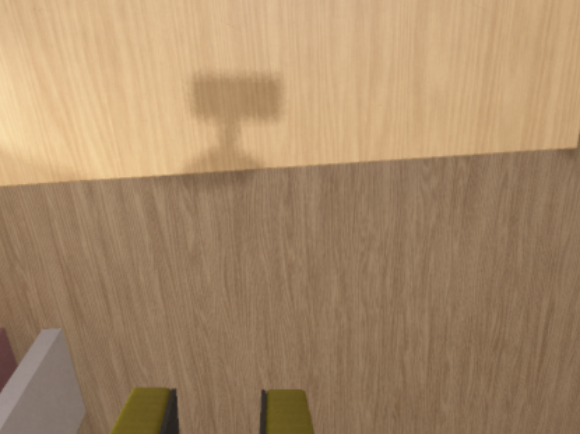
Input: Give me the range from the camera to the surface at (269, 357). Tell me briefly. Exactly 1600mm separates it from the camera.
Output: Measured from the camera, the surface at (269, 357) is 1600mm away.
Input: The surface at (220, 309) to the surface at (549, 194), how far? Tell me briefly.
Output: Going straight from the surface at (220, 309) to the surface at (549, 194) covers 1000mm.
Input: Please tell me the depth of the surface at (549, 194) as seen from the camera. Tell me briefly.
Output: The surface at (549, 194) sits 1390mm from the camera.
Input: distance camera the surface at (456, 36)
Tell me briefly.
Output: Along the camera's viewing axis, the surface at (456, 36) is 412mm out.
